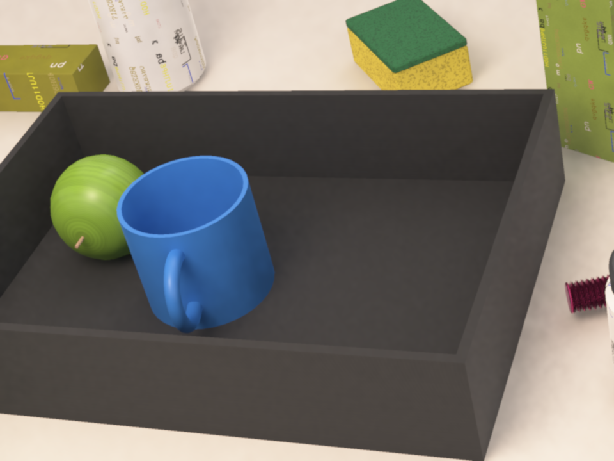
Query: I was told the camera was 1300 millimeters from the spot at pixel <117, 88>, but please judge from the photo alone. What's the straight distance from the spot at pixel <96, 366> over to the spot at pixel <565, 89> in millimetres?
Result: about 373 millimeters
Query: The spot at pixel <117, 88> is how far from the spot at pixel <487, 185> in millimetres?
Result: about 383 millimeters
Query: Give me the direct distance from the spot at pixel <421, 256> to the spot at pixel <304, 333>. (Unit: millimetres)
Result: about 98 millimeters
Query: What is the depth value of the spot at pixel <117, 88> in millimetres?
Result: about 1168 millimeters
